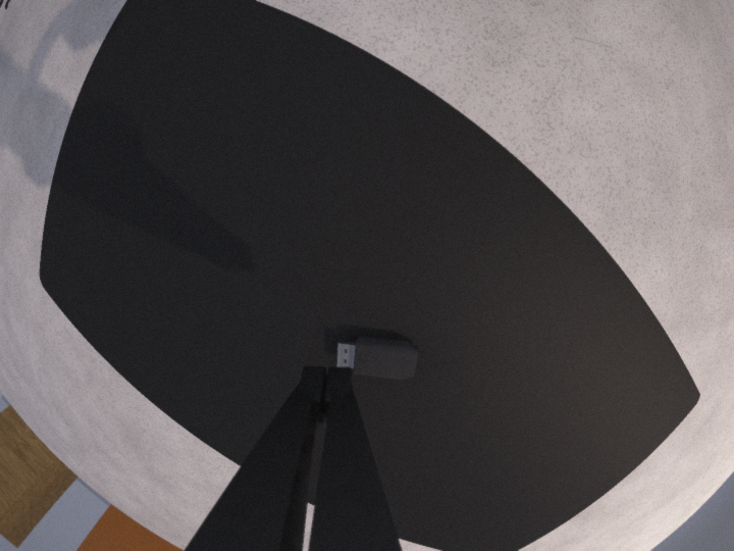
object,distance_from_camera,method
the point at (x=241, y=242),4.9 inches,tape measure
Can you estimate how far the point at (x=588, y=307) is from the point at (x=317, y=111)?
5.6 inches.
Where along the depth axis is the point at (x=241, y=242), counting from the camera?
4.9 inches.
